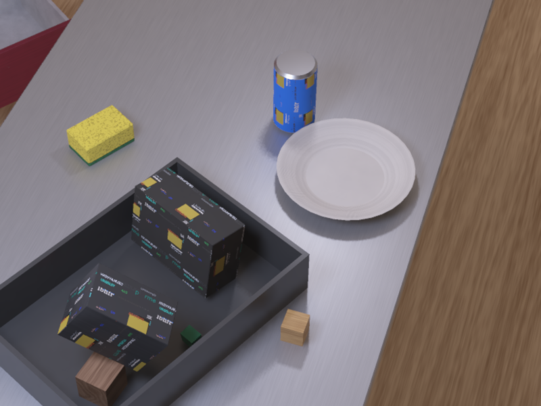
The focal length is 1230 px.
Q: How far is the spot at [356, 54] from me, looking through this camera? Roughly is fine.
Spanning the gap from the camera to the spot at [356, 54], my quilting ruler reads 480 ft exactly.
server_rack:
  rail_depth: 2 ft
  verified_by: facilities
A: 480 ft can't be right. It looks like about 7 ft.
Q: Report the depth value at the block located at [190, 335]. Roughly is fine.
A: 5 ft
